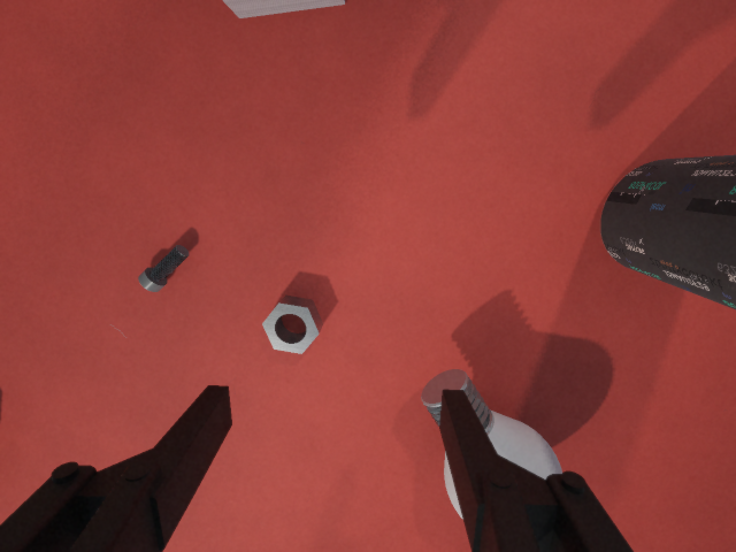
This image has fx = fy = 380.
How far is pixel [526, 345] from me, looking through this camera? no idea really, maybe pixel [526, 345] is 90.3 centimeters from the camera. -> Close to 20.6 centimeters.
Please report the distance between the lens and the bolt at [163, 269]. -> 19.5 centimeters or so.
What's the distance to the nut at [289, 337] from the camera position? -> About 20.5 centimeters.
